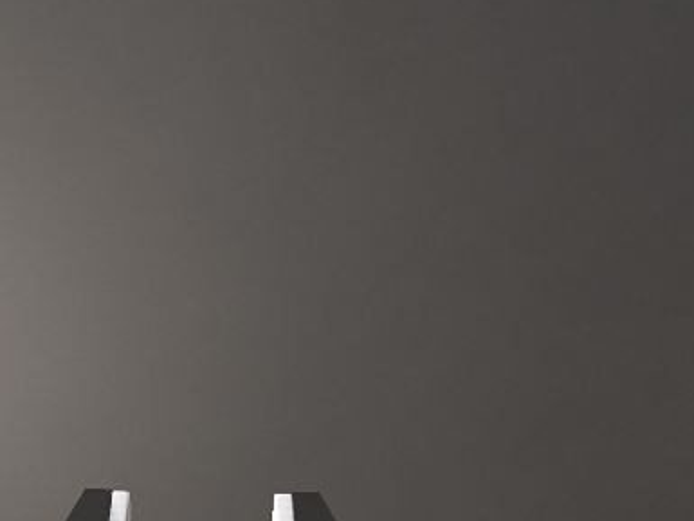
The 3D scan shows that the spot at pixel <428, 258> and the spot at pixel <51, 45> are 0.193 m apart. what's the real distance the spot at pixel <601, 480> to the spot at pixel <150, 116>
Straight line: 0.255 m.
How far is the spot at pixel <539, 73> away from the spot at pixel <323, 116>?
0.091 m
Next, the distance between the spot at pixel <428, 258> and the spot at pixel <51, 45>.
Straight line: 0.193 m.
